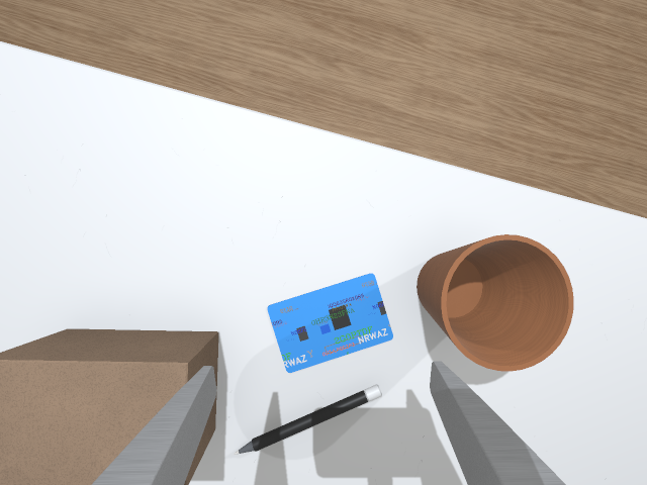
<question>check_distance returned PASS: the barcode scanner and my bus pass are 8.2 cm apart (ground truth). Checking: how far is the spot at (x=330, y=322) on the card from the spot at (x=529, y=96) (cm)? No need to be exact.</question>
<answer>~99 cm</answer>
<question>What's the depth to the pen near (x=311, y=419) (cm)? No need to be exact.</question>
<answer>~25 cm</answer>
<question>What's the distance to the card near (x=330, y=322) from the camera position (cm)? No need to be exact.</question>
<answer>~26 cm</answer>
